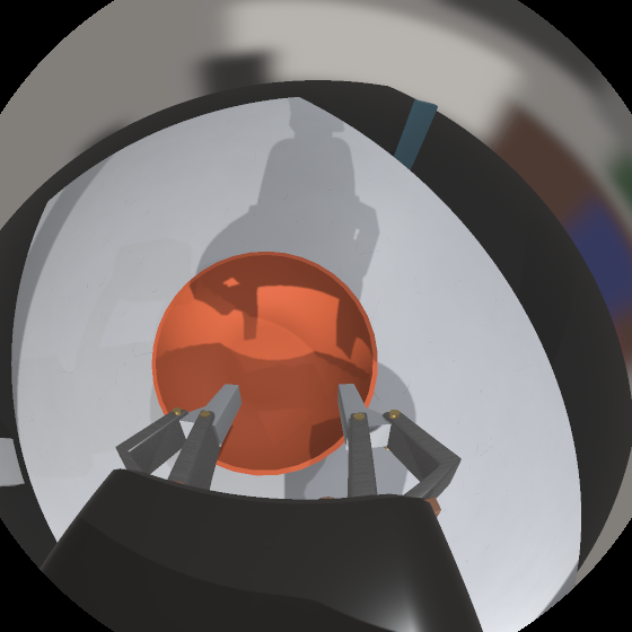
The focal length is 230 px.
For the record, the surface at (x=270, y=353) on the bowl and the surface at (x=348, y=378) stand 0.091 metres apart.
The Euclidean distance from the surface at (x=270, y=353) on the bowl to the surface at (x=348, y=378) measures 0.091 metres.
